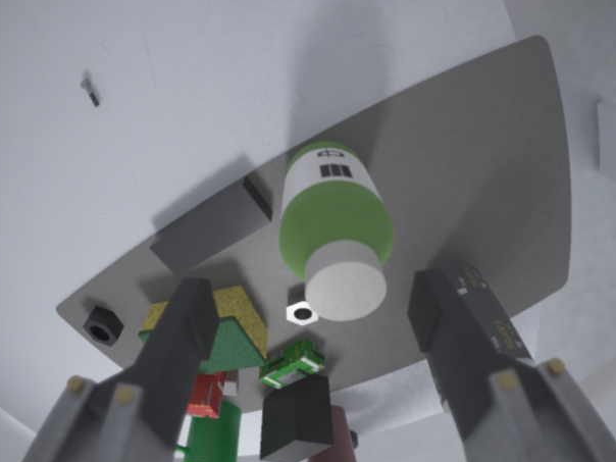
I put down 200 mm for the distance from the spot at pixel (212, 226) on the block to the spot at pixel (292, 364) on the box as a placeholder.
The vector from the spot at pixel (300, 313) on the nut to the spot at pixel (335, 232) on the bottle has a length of 161 mm.
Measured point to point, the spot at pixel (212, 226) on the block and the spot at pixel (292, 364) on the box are 156 mm apart.
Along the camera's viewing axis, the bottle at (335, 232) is 117 mm out.
